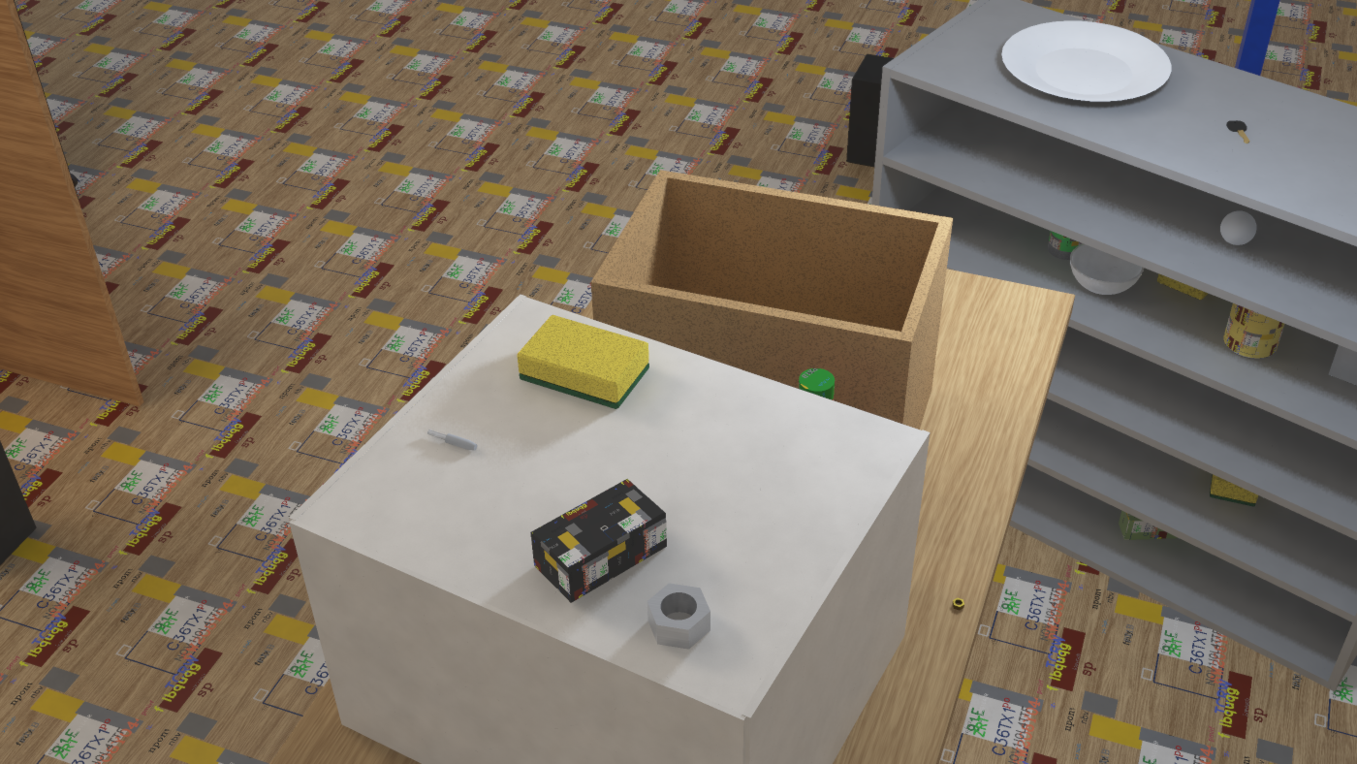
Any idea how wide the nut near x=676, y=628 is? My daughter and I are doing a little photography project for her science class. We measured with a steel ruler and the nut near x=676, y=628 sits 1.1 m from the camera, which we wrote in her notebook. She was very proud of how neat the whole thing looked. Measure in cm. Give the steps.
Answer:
Depth = 110.0 cm, as given
Opposite edges: (647, 616), (710, 616)
Size in pixels = 710 - 647 = 63 px
Focal length ≈ 1510 px
Physical size = depth * size in pixels / focal length = 110.0 * 63 / 1510 = 4.6 cm
